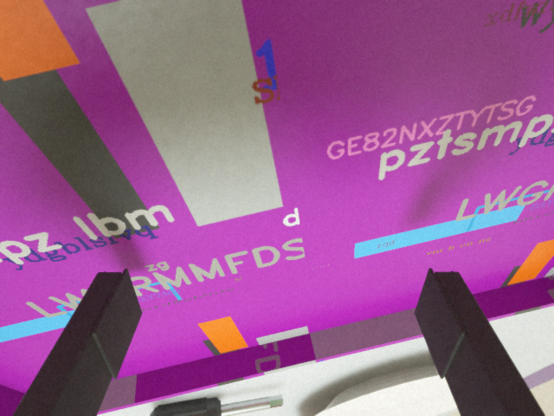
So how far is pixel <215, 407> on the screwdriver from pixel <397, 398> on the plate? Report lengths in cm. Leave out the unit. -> 21.1
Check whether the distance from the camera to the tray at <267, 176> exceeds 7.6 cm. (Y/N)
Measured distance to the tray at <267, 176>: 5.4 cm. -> N
